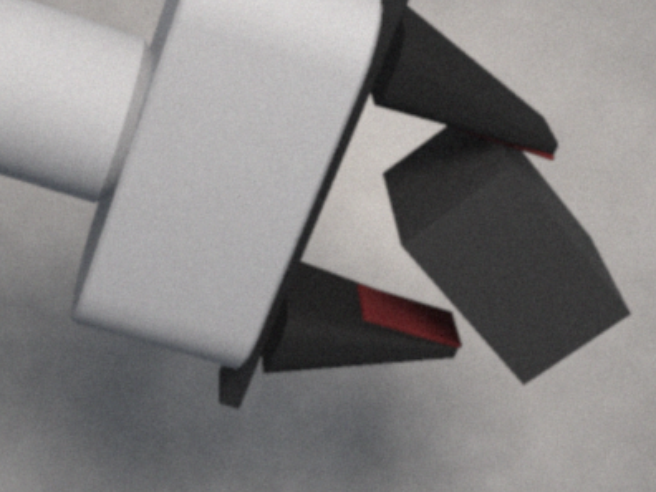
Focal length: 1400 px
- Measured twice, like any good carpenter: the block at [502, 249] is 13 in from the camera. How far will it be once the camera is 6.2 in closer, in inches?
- 6.8 in.
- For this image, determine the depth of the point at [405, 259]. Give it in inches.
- About 23.8 in.
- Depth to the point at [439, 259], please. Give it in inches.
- About 13 in.
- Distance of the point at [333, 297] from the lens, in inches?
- About 14 in.
